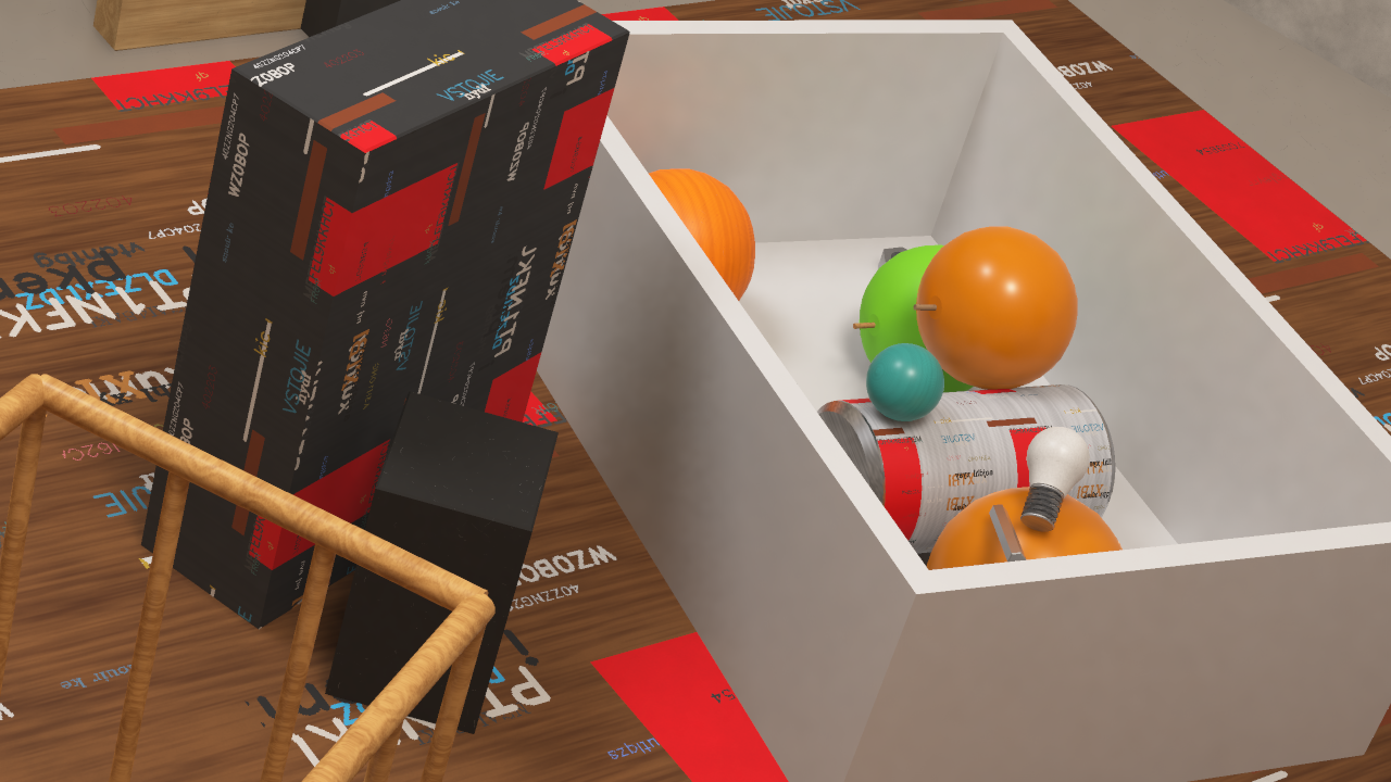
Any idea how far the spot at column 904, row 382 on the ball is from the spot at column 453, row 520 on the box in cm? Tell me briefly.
About 22.9 centimetres apart.

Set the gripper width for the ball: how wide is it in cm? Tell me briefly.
Something like 3.1 centimetres.

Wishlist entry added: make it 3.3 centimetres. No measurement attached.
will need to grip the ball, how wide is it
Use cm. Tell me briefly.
It measures about 3.1 centimetres.

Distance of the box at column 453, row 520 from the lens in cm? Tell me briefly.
The depth is 105.2 centimetres.

